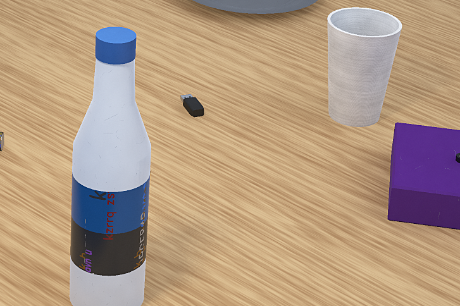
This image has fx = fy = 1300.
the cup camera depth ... 4.3 feet
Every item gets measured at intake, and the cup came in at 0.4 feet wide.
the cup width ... 0.4 feet
